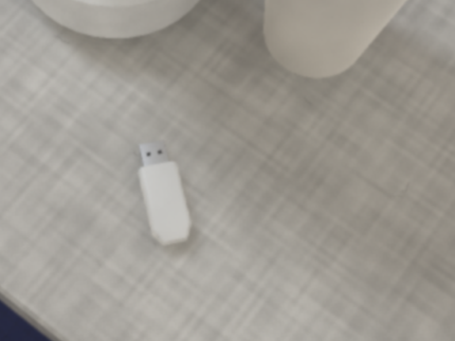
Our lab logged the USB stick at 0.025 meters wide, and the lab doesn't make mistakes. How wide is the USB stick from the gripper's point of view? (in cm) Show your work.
True size ≈ 2.5 cm, as given
There's nothing to calculate: the width is 2.5 cm.
